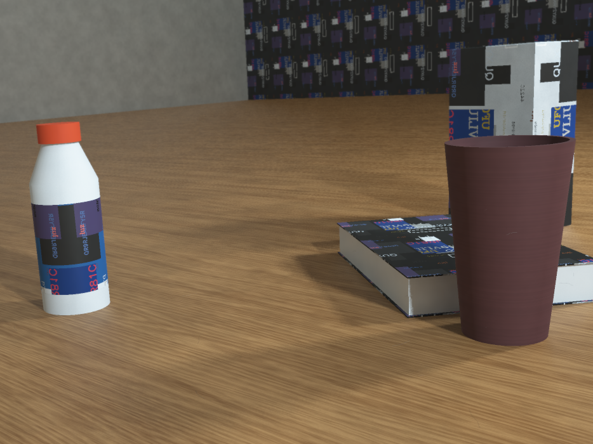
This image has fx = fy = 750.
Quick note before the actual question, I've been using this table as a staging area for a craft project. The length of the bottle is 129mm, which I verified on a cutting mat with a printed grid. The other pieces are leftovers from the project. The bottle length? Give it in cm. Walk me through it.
Actual size = 12.9 cm (your figure)
No estimate is needed, so the answer is 12.9 cm.
